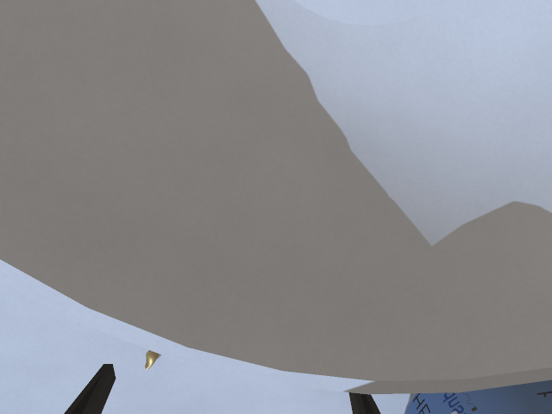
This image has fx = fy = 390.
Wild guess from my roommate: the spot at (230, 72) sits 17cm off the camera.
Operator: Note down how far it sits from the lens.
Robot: I'd say 8.7cm.
